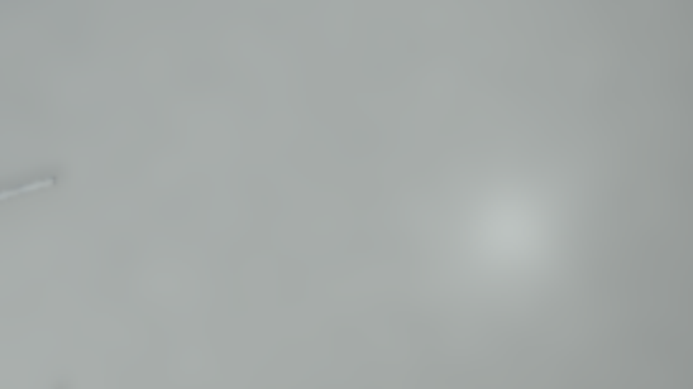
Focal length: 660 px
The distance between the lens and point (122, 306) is 10 inches.
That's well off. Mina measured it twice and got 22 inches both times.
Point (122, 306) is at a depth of 22 inches.
